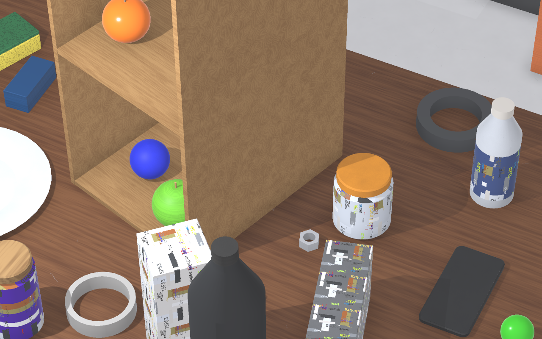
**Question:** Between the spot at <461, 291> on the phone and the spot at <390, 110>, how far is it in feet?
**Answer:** 1.2 feet.

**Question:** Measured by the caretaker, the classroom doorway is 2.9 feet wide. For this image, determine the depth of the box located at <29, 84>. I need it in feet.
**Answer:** 7.6 feet.

